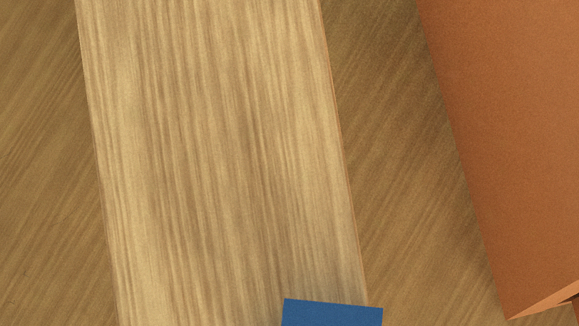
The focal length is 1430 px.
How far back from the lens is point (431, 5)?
64.7 centimeters from the camera.
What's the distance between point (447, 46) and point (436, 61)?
They're about 3.5 centimeters apart.
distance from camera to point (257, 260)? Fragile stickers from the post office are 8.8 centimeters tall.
It's roughly 45.7 centimeters from the lens.
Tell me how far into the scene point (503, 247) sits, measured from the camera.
Its depth is about 61.8 centimeters.
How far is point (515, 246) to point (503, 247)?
About 2.5 centimeters, straight-line.
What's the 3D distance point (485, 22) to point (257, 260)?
roughly 15.2 centimeters
